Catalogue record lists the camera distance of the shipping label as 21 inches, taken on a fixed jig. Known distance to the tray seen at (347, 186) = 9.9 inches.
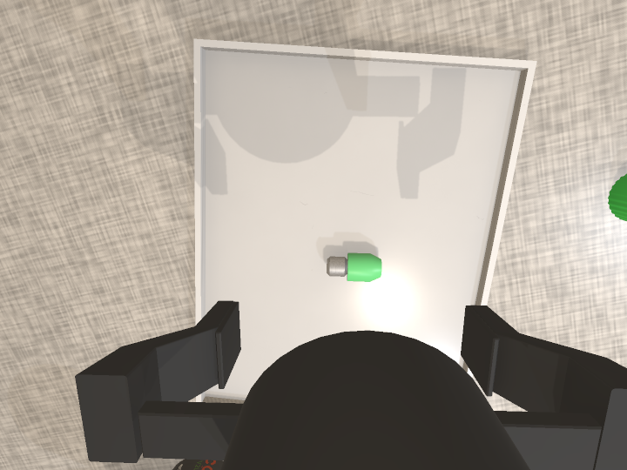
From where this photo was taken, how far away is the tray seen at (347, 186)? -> The depth is 9.9 inches.
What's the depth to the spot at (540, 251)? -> It's 10.1 inches away.
